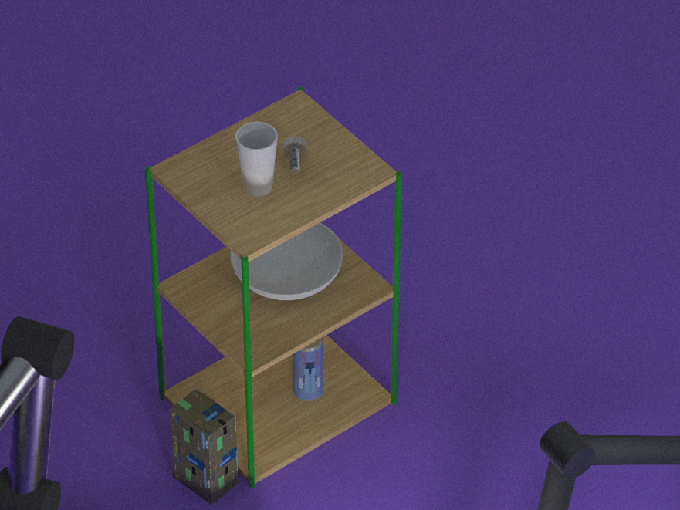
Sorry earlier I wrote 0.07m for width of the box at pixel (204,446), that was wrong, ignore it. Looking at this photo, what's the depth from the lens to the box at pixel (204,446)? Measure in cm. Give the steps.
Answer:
Physical size ≈ 11.2 cm
Opposite edges: (172, 447), (236, 445)
Apparent size = sqrt((236 - 172)^2 + (447 - 445)^2) = 64 px
Focal length ≈ 2950 px
Distance = focal length * physical size / apparent size = 2950 * 11.2 / 64 = 516.2 cm
